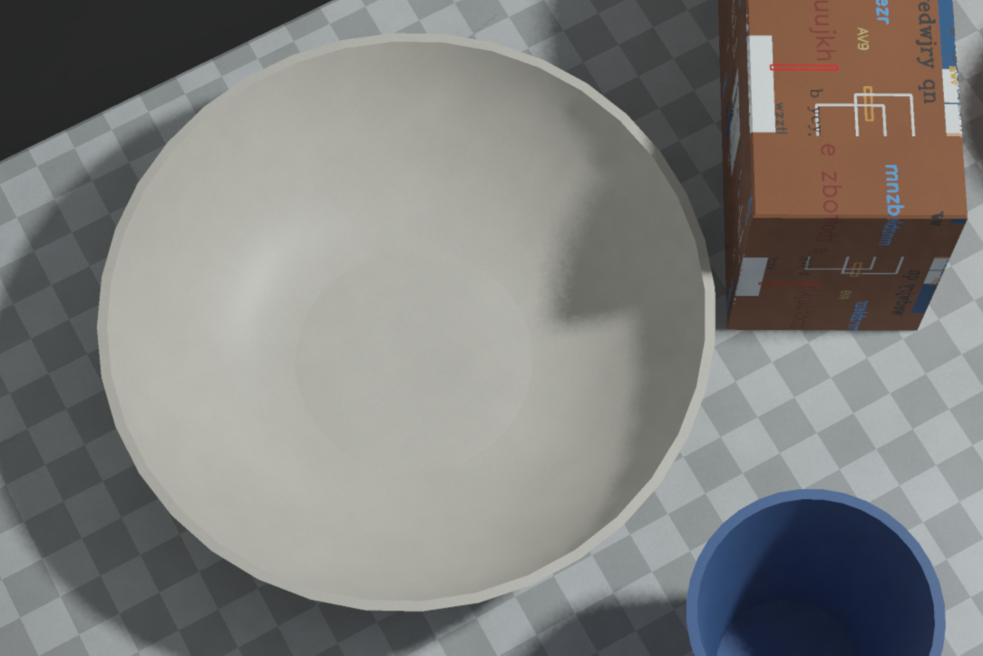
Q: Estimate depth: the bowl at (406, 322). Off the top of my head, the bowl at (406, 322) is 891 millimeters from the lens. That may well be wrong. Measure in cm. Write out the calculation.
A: True size ≈ 18.7 cm
Opposite edges: (97, 322), (715, 322)
Size in the image = 715 − 97 = 618 px
Focal length ≈ 2290 px
Depth = focal length × true size / size in the image = 2290 × 18.7 / 618 = 69.3 cm
